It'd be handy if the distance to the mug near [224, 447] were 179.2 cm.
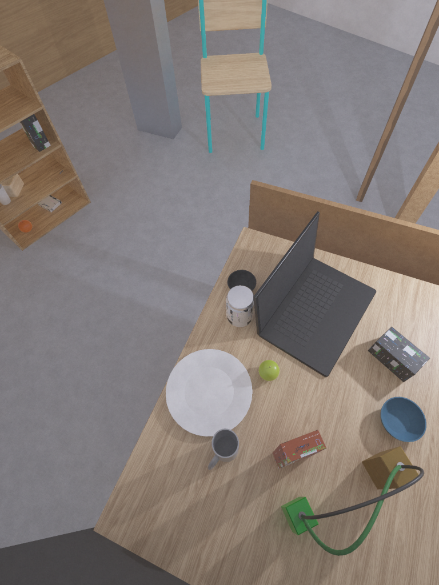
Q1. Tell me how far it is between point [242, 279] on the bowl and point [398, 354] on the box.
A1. roughly 52.4 cm

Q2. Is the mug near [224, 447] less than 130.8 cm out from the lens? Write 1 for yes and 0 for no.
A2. 1

